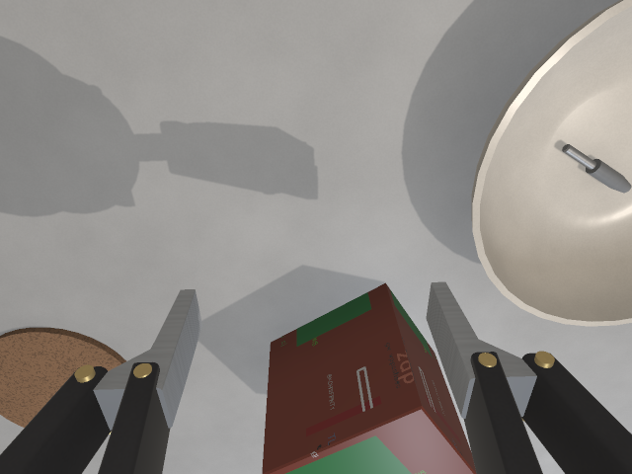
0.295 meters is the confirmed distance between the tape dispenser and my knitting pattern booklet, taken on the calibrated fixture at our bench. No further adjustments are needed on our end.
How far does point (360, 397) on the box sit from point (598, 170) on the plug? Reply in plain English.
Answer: The vector from point (598, 170) on the plug to point (360, 397) on the box has a length of 0.145 meters.
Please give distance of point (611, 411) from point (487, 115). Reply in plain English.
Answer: Going straight from point (611, 411) to point (487, 115) covers 0.243 meters.
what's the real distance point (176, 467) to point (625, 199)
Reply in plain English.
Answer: Straight-line distance, point (176, 467) to point (625, 199): 0.327 meters.
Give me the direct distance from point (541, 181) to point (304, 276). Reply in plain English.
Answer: The Euclidean distance from point (541, 181) to point (304, 276) measures 0.124 meters.
